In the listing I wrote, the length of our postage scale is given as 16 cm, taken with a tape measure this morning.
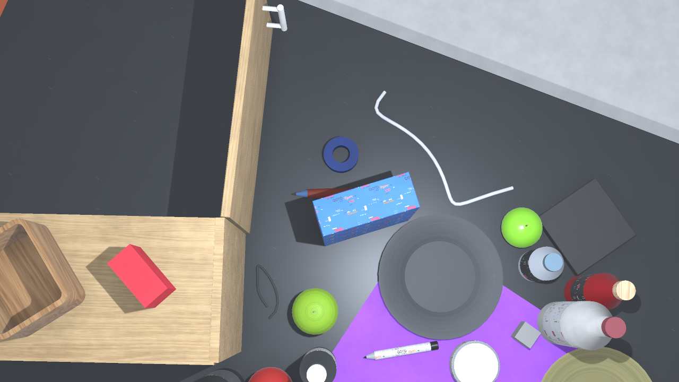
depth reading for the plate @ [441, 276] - 145.9 cm.
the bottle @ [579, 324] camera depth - 124 cm.
